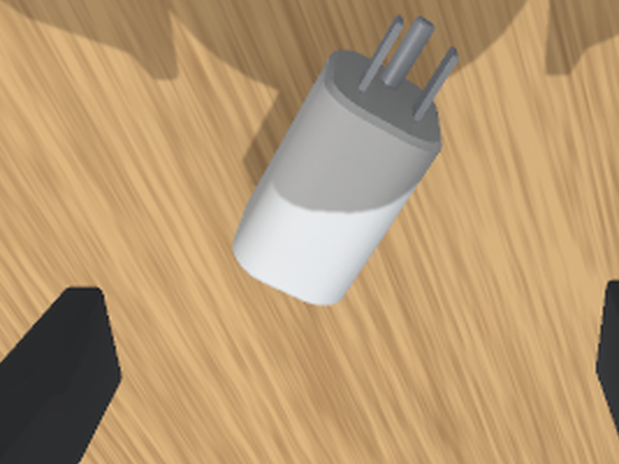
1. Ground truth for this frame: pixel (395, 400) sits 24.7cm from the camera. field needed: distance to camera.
24.7cm.
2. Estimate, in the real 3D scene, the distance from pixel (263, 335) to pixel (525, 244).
Straight line: 8.4cm.
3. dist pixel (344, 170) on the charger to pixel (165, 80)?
It comes to 6.2cm.
